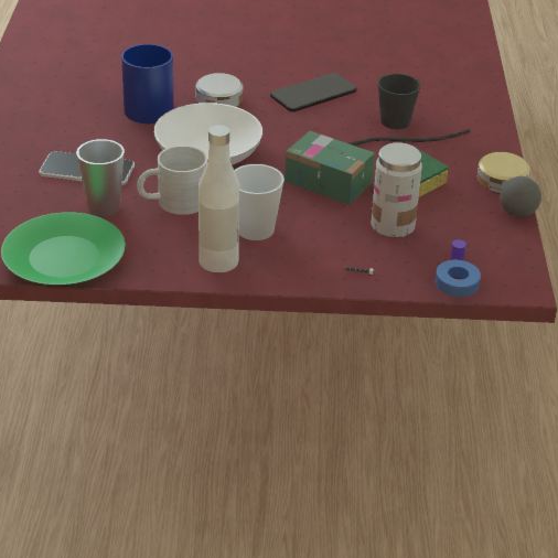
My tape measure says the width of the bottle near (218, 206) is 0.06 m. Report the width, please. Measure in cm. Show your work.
True size ≈ 6.0 cm, as given
There's nothing to calculate: the width is 6.0 cm.
